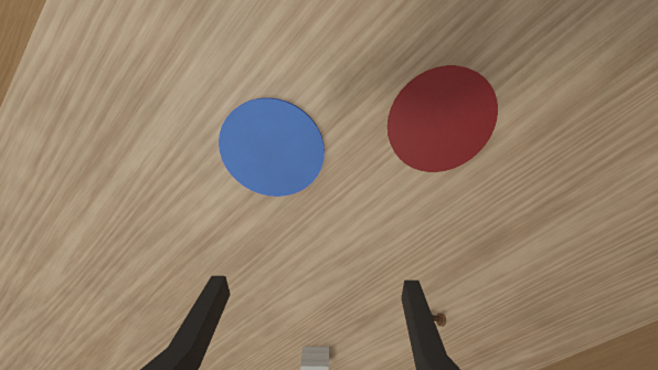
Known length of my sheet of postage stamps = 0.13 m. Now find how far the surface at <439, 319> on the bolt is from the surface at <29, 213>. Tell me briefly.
Looks like 0.459 m.

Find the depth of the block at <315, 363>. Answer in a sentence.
I'd say 0.373 m.

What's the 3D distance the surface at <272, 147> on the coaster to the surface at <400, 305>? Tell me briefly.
Somewhere around 0.25 m.

